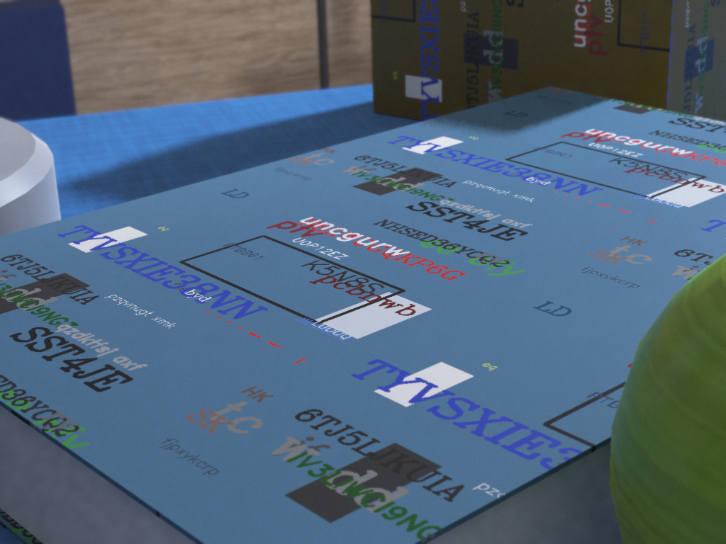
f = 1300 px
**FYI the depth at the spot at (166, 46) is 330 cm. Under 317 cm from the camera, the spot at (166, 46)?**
No.

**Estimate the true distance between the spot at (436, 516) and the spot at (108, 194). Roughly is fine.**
Approx. 27 cm.

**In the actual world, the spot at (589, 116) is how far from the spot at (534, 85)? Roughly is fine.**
Approx. 8 cm.

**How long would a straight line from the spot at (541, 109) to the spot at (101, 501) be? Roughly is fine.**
Approx. 24 cm.

